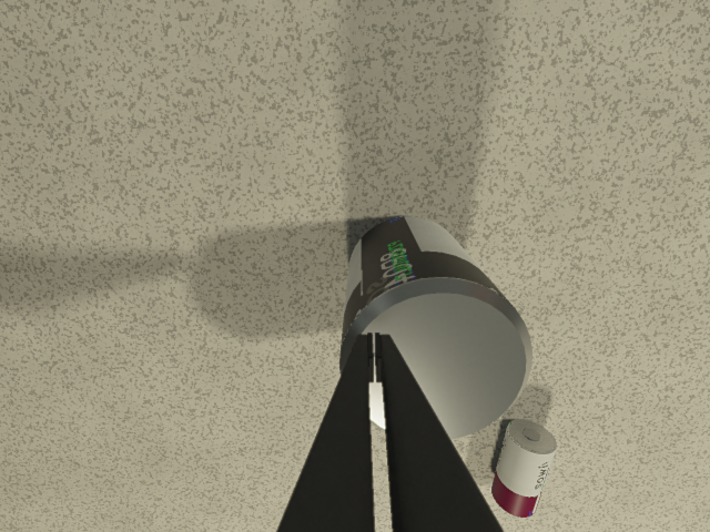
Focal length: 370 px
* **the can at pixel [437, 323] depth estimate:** 13.3 centimeters.
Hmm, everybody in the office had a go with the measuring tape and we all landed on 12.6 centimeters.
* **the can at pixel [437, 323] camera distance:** 12.6 centimeters.
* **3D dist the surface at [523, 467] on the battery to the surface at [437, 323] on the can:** 18.5 centimeters.
